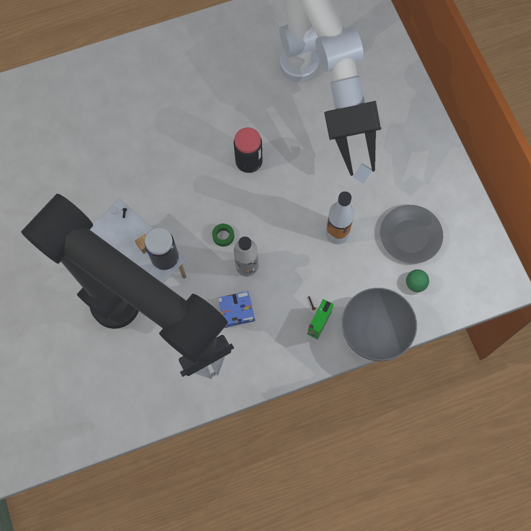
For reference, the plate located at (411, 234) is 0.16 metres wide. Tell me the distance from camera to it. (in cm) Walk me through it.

Actual size ~ 16.0 cm, as given
Edges: (380, 234), (443, 234)
Apparent size = 443 - 380 = 63 px
Focal length ~ 790 px
Distance from the camera = focal length * actual size / apparent size = 790 * 16.0 / 63 = 200.6 cm
